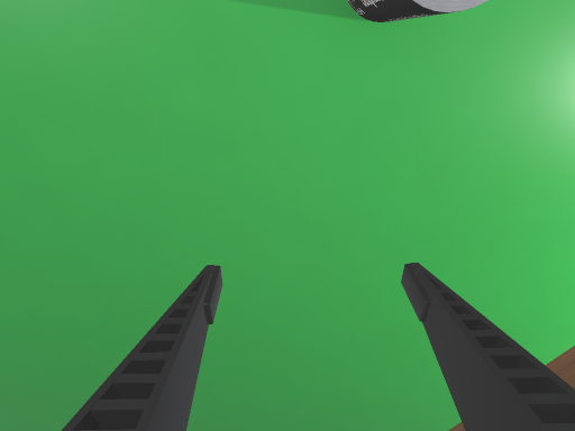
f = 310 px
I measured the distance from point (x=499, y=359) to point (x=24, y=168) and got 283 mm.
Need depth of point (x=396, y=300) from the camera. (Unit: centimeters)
28.6 cm

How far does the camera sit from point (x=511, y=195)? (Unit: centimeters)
23.5 cm

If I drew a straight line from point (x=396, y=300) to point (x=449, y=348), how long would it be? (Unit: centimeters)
23.3 cm

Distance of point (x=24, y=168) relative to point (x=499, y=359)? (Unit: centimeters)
28.3 cm

